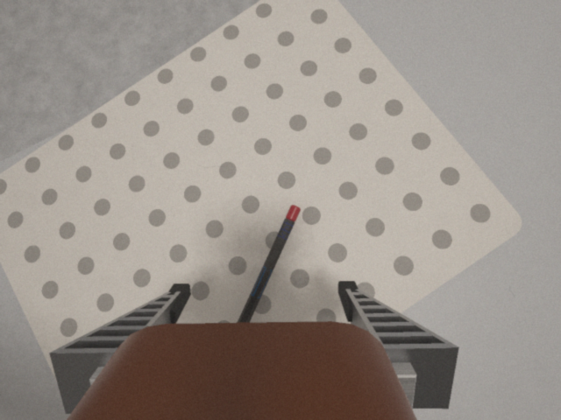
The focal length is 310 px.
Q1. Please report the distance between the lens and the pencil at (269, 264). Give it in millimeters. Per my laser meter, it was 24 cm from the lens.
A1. 240 mm.

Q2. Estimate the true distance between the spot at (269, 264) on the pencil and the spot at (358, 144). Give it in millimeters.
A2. 122 mm.

